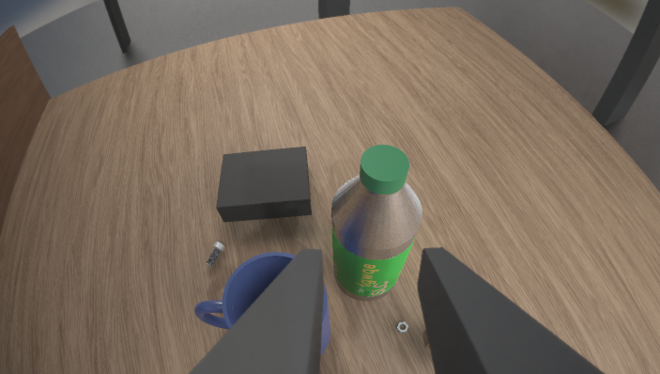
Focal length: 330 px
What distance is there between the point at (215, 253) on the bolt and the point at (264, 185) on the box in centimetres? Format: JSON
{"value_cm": 9.2}

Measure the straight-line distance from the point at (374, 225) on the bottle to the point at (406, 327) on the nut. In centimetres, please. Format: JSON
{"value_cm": 14}

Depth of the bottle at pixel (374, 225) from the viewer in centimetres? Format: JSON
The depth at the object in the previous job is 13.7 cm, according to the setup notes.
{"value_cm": 21.2}

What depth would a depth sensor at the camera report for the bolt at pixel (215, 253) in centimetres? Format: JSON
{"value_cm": 33.5}

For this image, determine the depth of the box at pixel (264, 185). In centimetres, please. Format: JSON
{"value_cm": 36.1}

